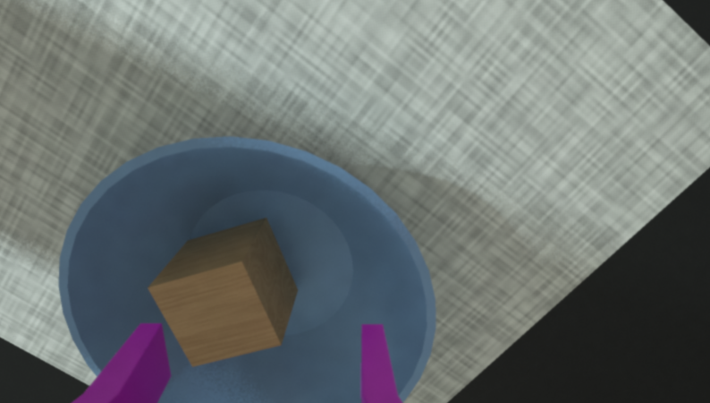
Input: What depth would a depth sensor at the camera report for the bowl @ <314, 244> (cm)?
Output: 18.4 centimetres
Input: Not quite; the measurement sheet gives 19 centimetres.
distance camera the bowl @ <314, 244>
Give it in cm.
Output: 19 centimetres
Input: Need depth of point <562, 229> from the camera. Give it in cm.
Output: 18.6 centimetres
